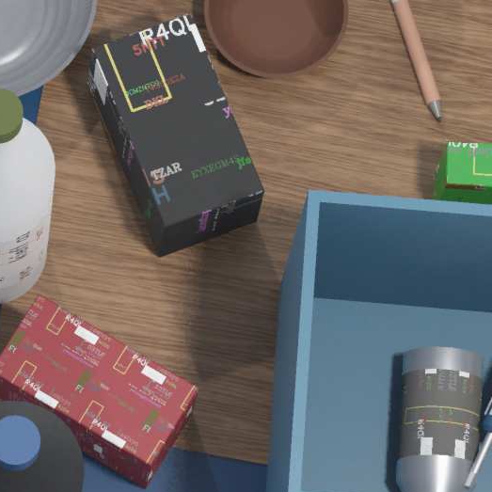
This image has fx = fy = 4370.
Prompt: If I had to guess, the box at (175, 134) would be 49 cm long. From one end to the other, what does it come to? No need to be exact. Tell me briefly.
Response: About 15 cm.

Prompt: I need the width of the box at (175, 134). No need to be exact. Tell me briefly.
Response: 8 cm wide.

